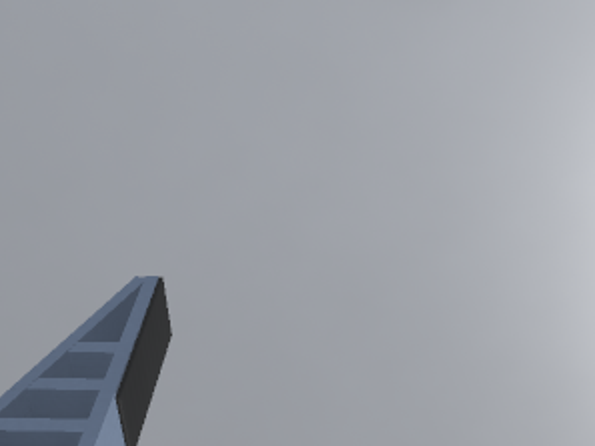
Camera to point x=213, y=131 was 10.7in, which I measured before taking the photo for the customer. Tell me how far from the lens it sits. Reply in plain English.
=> It's 10.7in away.
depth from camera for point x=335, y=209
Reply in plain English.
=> The camera is 11.2in from point x=335, y=209.
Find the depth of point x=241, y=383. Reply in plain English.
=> 13.1in from the camera.
